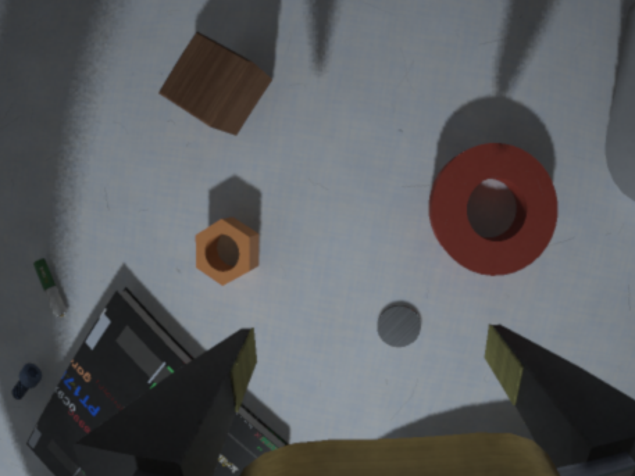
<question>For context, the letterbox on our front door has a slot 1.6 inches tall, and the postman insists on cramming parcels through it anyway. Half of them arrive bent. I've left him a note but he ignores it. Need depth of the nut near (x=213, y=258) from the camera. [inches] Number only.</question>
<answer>9.1</answer>
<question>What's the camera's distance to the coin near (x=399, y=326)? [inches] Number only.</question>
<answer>8.8</answer>
